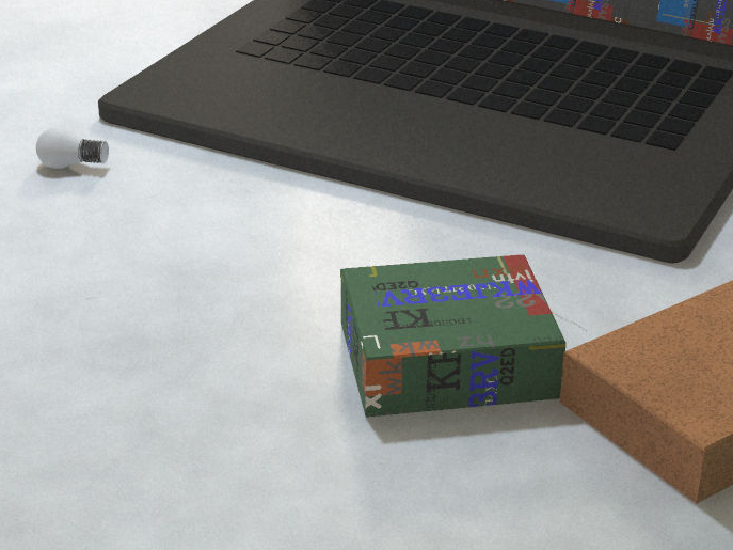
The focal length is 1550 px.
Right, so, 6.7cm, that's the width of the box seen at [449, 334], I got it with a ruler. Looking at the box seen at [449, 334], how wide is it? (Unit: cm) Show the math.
Physical size ≈ 6.7 cm (given)
So the width is 6.7 cm.
